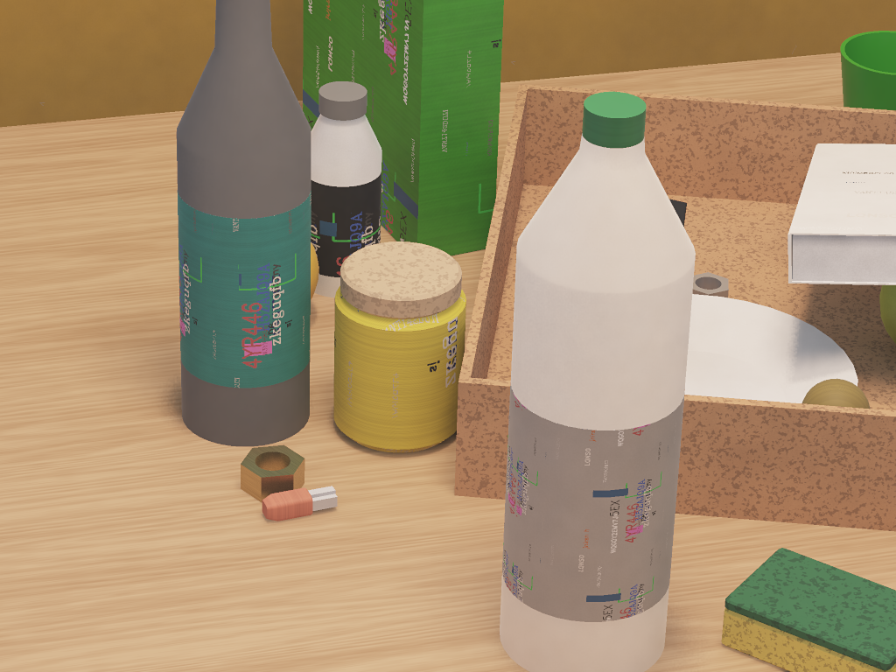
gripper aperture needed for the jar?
approximately 0.07 metres
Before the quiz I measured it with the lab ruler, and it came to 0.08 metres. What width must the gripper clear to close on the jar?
0.08 metres
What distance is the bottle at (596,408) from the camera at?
approximately 1.55 metres
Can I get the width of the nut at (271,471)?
approximately 0.04 metres
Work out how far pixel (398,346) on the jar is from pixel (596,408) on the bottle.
approximately 0.27 metres
